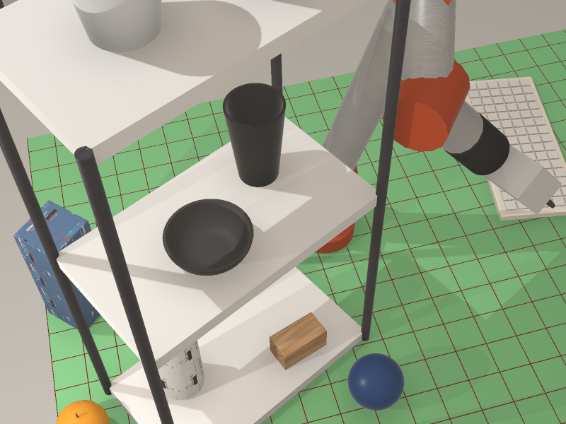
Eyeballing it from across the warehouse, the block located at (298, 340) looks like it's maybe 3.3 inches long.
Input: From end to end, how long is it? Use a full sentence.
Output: The span of the block located at (298, 340) along its longest direction is 2.9 inches.
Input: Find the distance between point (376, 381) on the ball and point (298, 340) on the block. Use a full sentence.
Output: A string stretched from point (376, 381) on the ball to point (298, 340) on the block would measure 4.7 inches.
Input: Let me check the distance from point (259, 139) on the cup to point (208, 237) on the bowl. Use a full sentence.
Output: In the real scene, point (259, 139) on the cup and point (208, 237) on the bowl are separated by 4.6 inches, point to point.
